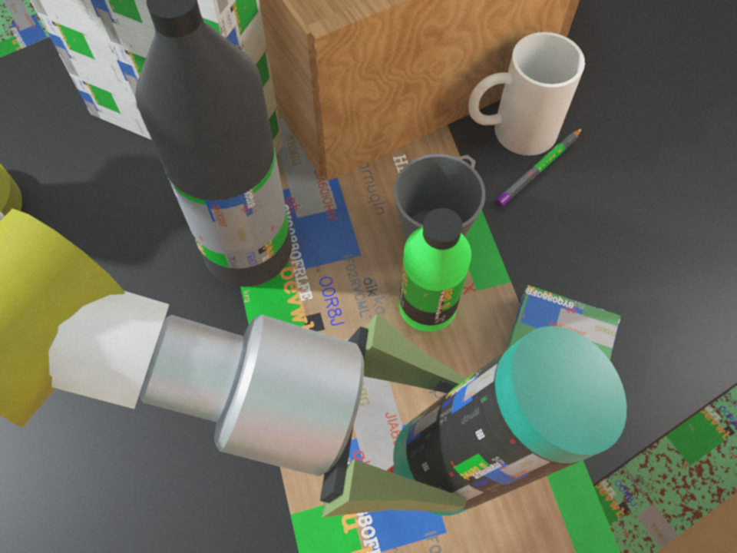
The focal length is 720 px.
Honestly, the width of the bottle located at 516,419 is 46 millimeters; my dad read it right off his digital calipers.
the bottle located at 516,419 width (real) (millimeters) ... 46
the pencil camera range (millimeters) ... 560
